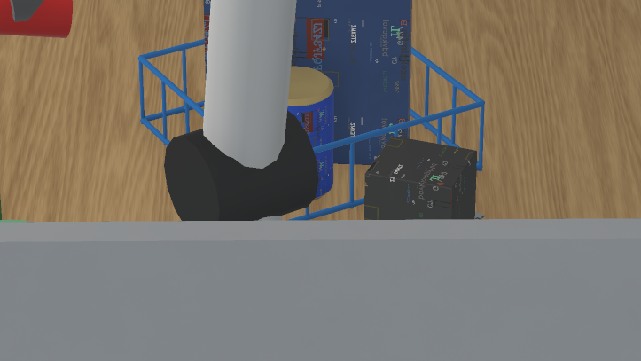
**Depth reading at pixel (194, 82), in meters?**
2.72 metres

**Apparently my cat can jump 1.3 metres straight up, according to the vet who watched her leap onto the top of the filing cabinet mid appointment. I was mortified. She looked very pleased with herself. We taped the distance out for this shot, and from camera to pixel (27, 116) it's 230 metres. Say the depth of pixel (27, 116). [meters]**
That 230 metres doesn't fit this picture. I'd estimate 2.66 metres.

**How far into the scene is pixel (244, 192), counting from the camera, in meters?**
2.25 metres

